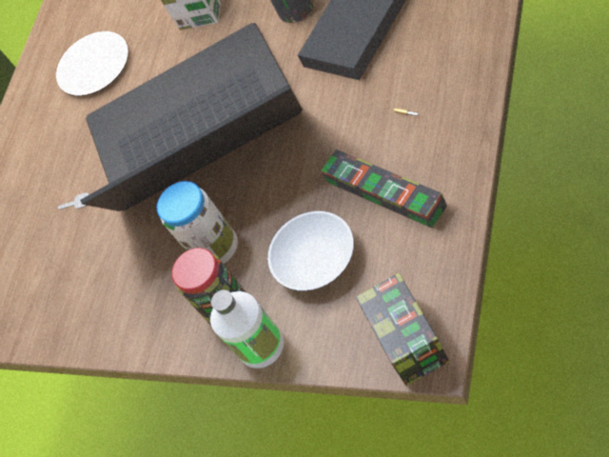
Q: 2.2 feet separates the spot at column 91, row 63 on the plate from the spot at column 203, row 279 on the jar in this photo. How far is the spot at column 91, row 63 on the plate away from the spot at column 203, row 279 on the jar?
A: 2.2 feet
